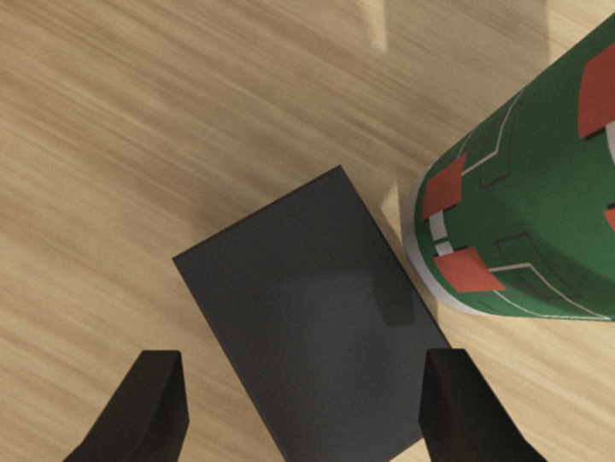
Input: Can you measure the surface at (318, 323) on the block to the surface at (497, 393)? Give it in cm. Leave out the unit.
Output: 7.6
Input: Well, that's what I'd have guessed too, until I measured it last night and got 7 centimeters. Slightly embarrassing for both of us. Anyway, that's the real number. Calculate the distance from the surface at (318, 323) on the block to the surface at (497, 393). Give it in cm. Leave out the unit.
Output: 7
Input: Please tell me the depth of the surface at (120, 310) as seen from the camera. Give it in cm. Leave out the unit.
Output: 13.8
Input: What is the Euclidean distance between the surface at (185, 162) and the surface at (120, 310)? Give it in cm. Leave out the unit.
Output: 4.9
